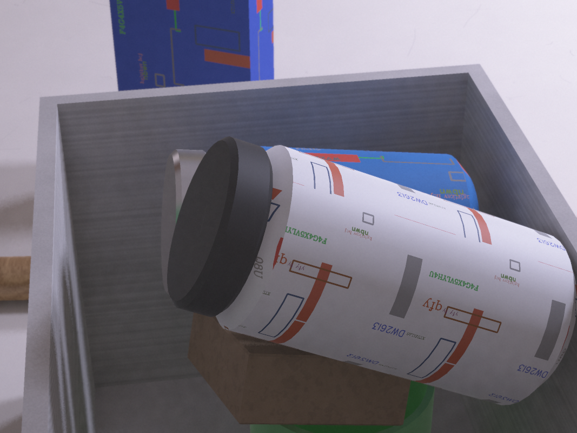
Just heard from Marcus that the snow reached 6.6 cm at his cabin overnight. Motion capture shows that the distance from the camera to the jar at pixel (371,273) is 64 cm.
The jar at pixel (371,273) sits 64 cm from the camera.
